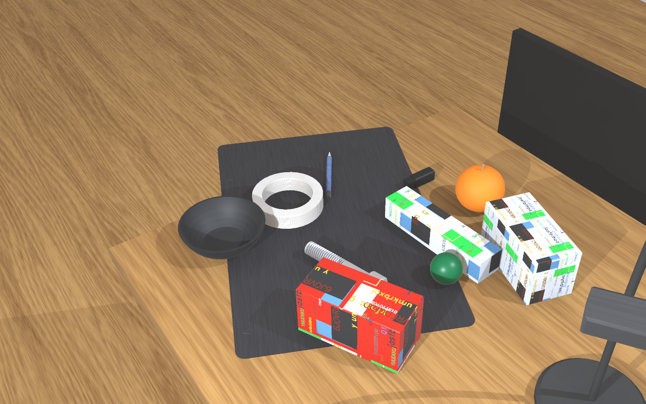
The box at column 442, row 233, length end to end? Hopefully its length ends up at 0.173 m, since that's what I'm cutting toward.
Around 0.185 m, longest side.

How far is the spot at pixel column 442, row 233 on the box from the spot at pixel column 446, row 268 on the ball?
approx 0.066 m

